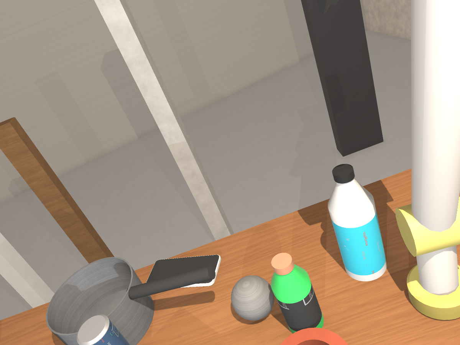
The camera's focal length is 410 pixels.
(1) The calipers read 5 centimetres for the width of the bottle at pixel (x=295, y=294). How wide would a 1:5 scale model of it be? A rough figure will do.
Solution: 1 centimetre.
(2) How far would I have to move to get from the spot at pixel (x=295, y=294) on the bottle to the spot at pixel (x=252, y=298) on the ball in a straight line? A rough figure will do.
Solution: 9 centimetres.
